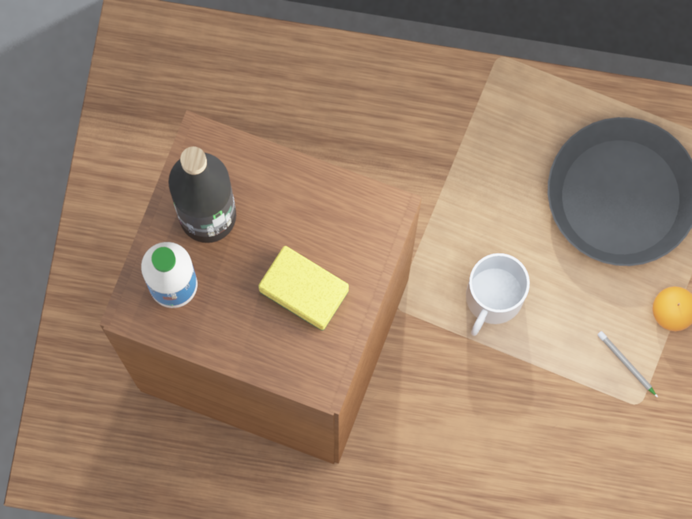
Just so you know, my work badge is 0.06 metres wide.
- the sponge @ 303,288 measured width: 0.07 metres
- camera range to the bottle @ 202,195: 2.73 metres
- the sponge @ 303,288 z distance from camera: 2.88 metres
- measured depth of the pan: 3.53 metres
